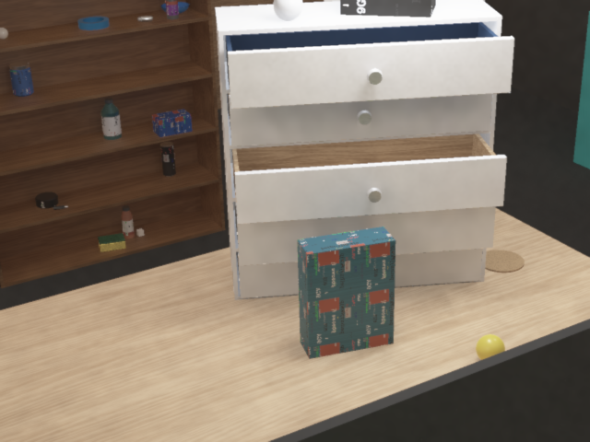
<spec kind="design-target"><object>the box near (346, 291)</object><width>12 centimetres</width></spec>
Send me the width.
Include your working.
Distance ≈ 177.2 cm
Edge pixels: (298, 294), (393, 291)
Apparent size = √((393 - 298)² + (294 - 291)²) = 95 px
Focal length ≈ 970 px
Physical size = distance × apparent size / focal length = 177.2 × 95 / 970 = 17.4 cm
